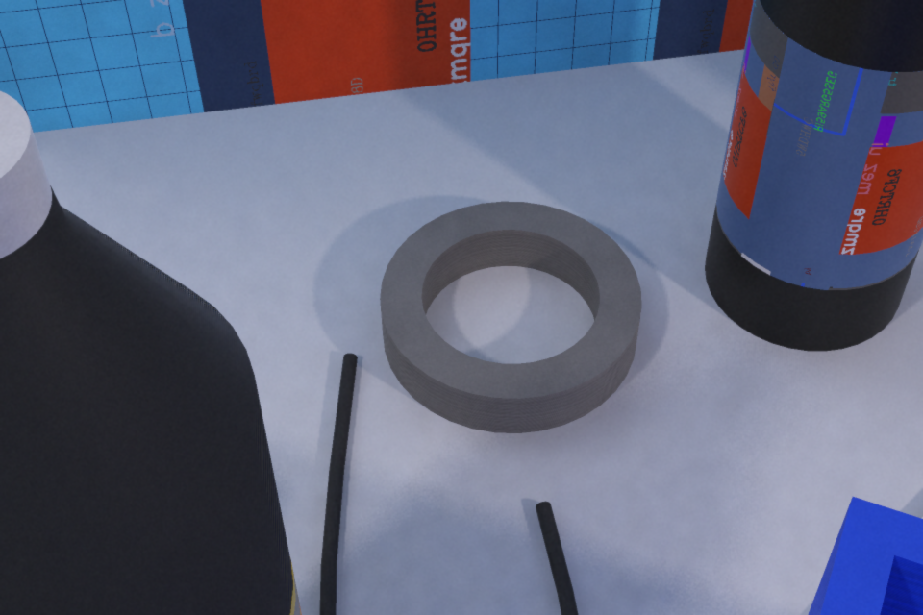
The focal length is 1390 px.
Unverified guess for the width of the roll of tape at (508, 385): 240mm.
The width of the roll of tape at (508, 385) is 108mm.
